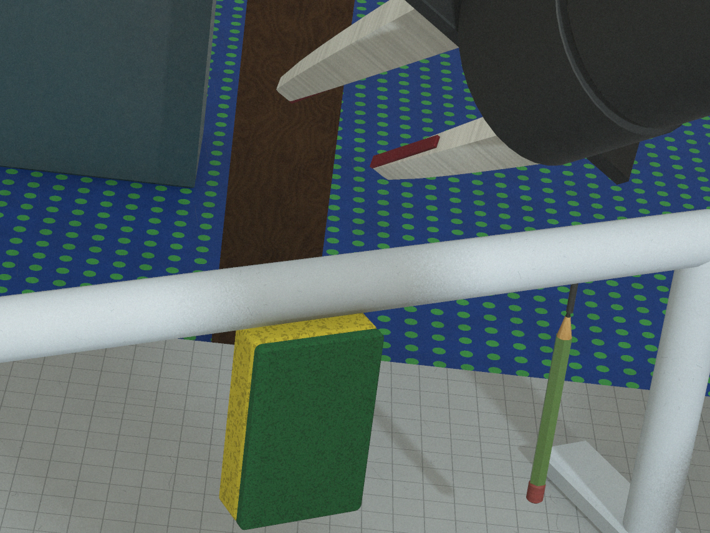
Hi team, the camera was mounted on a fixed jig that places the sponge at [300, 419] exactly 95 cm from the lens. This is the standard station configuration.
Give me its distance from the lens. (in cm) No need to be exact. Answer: In camera coordinates, the sponge at [300, 419] has a depth of 95 cm.
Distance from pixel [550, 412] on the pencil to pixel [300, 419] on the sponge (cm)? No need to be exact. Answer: The 3D distance between pixel [300, 419] on the sponge and pixel [550, 412] on the pencil comes to 14 cm.
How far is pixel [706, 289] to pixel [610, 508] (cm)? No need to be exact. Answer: Taking depth into account, pixel [706, 289] and pixel [610, 508] are 14 cm apart.
